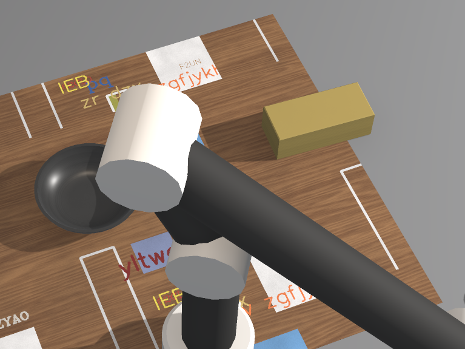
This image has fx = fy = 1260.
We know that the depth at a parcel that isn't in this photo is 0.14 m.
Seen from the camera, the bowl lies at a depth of 1.21 m.
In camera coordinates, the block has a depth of 1.23 m.
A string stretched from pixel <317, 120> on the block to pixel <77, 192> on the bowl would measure 0.24 m.
